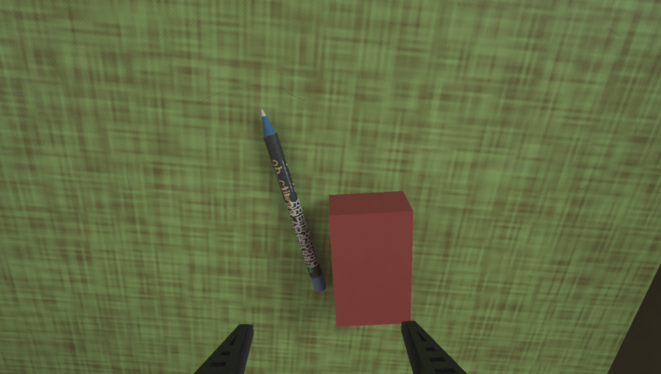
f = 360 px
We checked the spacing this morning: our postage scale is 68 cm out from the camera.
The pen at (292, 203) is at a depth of 25 cm.
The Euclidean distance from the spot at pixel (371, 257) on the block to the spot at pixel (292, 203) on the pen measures 6 cm.
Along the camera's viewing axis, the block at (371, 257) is 23 cm out.
